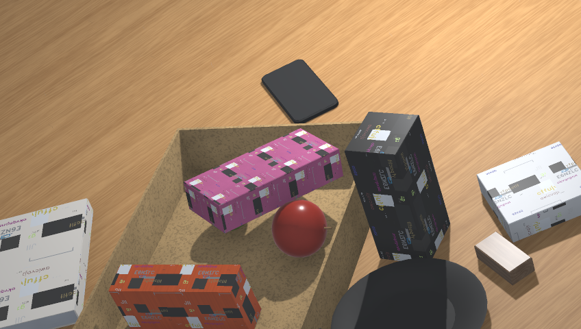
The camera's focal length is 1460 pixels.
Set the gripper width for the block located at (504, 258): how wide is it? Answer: 0.04 meters.
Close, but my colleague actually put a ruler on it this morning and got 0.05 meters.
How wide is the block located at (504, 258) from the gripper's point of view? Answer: 0.05 meters.
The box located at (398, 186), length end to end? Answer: 0.24 meters.
